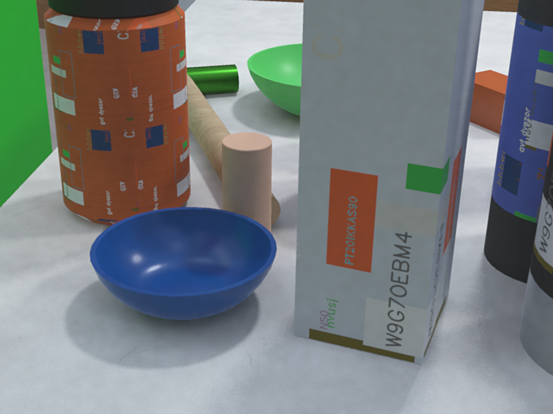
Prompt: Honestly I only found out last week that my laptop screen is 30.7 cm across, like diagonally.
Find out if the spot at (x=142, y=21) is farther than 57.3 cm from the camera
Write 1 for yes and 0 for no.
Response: 0

